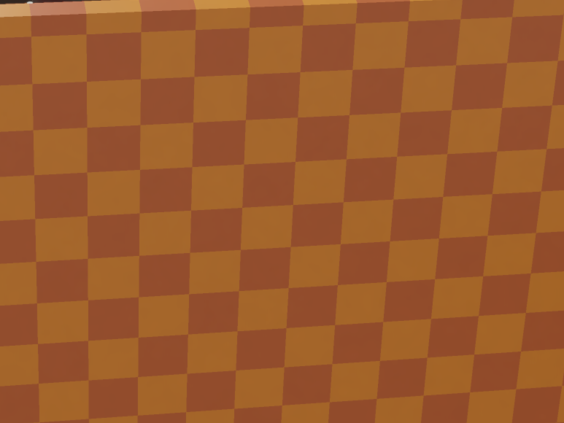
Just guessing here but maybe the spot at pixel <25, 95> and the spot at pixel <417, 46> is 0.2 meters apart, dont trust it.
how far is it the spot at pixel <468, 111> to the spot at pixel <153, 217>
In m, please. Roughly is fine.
0.3 meters
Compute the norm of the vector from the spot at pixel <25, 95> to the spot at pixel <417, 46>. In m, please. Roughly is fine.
0.3 meters
